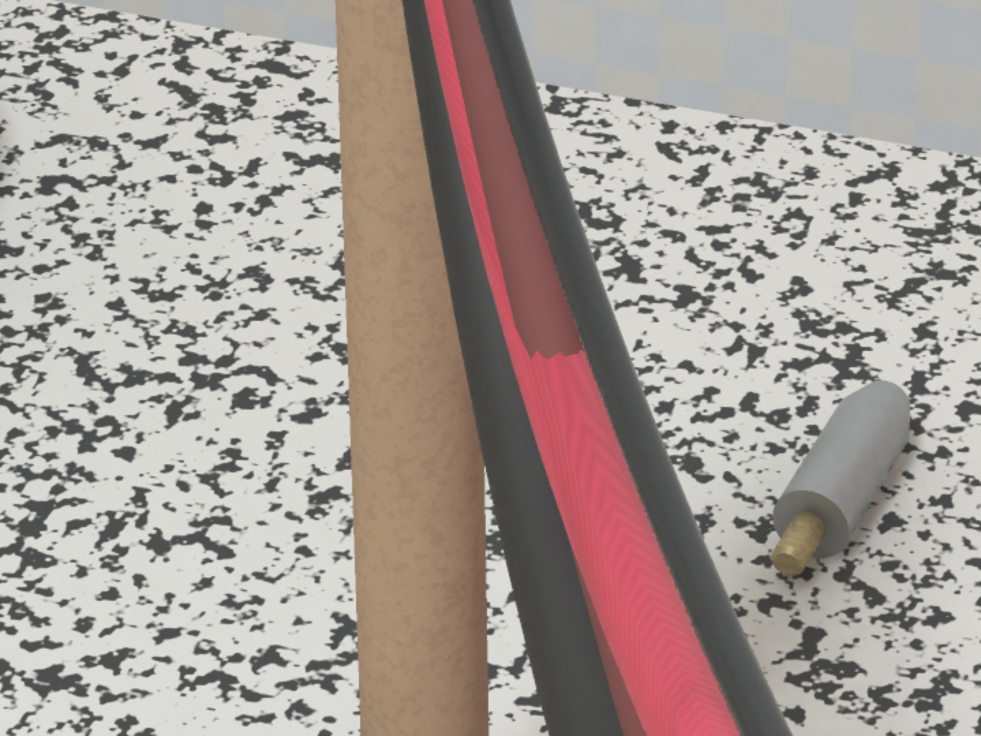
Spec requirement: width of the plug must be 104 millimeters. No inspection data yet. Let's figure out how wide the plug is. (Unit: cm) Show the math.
Depth ≈ 77.7 cm
Edge pixels: (806, 458), (872, 499)
Size in pixels = √((872 - 806)² + (499 - 458)²) = 78 px
Focal length ≈ 5070 px
Real size = depth · size in pixels / focal length = 77.7 · 78 / 5070 = 1.2 cm
